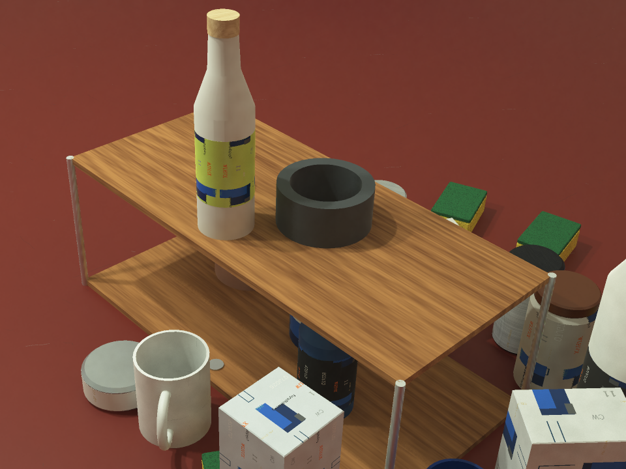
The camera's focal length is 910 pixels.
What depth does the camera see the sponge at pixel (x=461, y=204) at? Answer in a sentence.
The distance from the camera to the sponge at pixel (x=461, y=204) is 1307mm.

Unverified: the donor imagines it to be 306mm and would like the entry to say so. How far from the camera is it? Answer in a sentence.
The camera is separated from the sponge at pixel (x=461, y=204) by 1307mm.

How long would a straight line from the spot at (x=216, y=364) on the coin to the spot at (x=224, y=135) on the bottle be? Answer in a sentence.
In the real scene, the spot at (x=216, y=364) on the coin and the spot at (x=224, y=135) on the bottle are separated by 298mm, point to point.

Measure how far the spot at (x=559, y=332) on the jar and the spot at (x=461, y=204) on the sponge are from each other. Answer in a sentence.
Measured in 3D, the distance from the spot at (x=559, y=332) on the jar to the spot at (x=461, y=204) on the sponge is 371mm.

